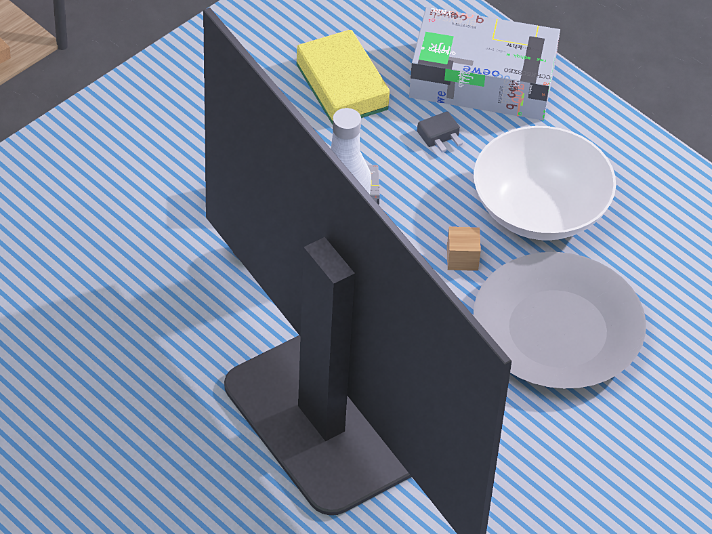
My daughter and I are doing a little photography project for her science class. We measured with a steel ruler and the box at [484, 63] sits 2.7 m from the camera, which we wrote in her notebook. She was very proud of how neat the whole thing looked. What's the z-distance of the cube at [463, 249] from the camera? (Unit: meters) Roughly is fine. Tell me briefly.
That's 2.6 m.
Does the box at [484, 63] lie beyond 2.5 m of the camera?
Yep
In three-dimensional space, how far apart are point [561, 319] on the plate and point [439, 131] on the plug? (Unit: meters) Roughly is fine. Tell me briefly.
0.3 m
